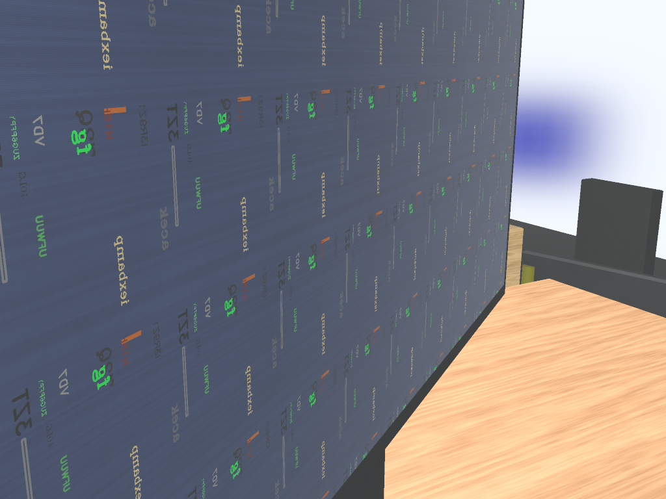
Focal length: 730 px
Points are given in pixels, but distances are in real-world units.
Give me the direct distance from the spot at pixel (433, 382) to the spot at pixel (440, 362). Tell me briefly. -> Looks like 0.015 m.
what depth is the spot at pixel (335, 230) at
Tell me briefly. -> About 0.293 m.
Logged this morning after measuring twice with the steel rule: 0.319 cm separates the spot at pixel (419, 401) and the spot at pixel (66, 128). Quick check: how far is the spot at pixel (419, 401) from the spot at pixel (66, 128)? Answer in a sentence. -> Roughly 0.319 m. The 0.319 cm figure must have the wrong number or unit.
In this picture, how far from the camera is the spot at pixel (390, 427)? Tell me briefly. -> Roughly 0.388 m from the viewpoint.
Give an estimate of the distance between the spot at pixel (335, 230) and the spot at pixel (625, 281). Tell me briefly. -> Somewhere around 1.256 m.
